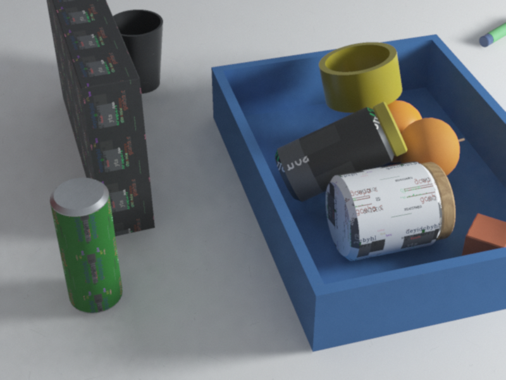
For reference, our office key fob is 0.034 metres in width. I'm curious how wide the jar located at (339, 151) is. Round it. Around 0.05 metres.
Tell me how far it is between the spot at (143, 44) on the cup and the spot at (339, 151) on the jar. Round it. Around 0.33 metres.
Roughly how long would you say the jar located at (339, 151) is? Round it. Around 0.13 metres.
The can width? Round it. Around 0.05 metres.
